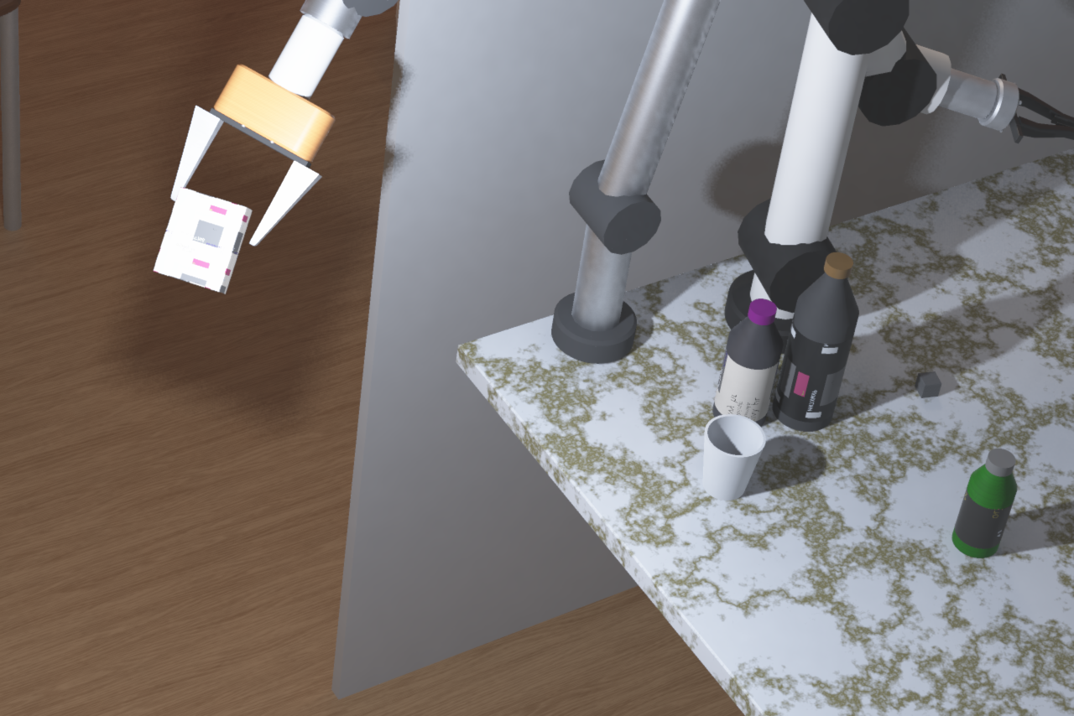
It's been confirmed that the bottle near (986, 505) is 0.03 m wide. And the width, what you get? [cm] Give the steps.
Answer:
Actual span: about 3.0 cm (your figure)
No estimate is needed, so the answer is 3.0 cm.
